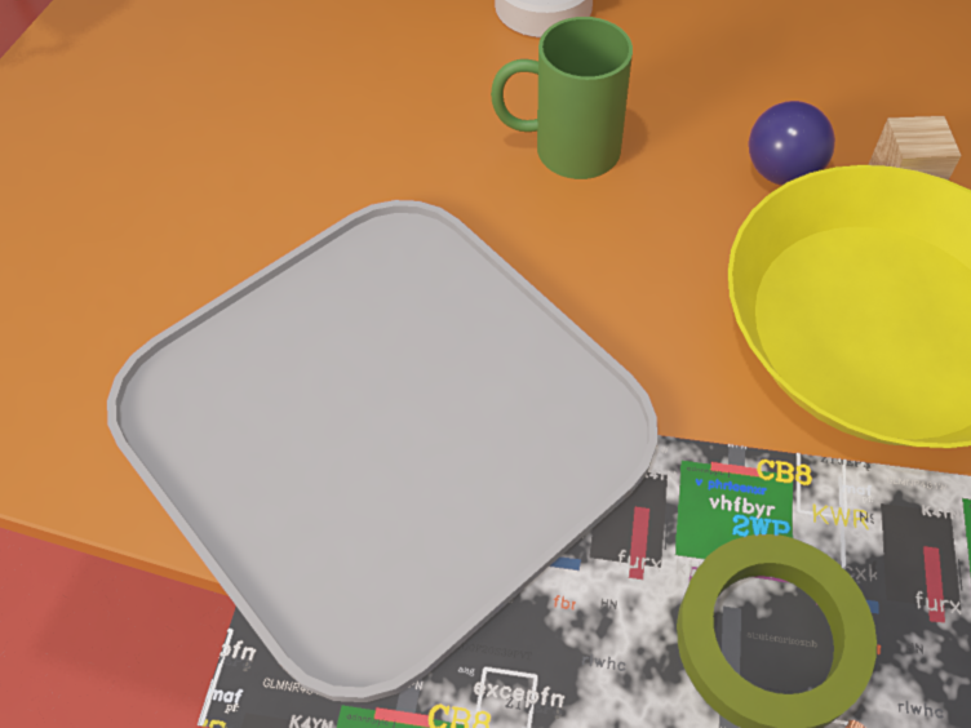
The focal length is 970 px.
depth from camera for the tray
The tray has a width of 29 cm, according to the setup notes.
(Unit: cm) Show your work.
True size ~ 29.0 cm (your figure)
Endpoints: (207, 567), (556, 308)
Size in the image = sqrt((556 - 207)**2 + (567 - 308)**2) = 435 px
Distance = focal length * true size / size in the image = 970 * 29.0 / 435 = 64.7 cm
